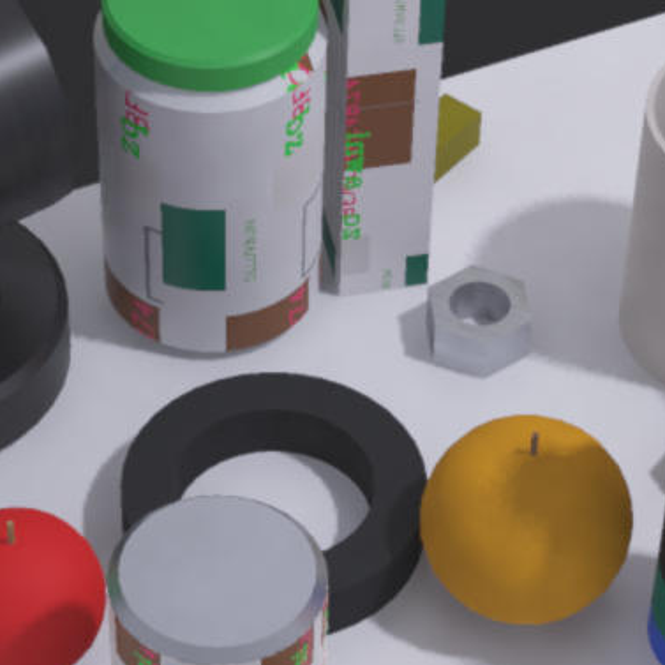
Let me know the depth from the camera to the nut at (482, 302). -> 1.3 meters
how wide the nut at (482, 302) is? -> 0.04 meters
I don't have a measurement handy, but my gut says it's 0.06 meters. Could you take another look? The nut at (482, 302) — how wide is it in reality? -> 0.04 meters
